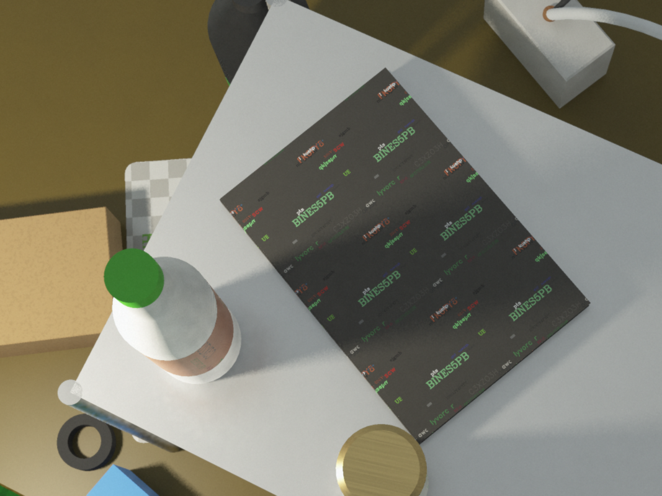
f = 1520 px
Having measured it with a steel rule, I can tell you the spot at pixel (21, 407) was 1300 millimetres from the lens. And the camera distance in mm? 1300 millimetres
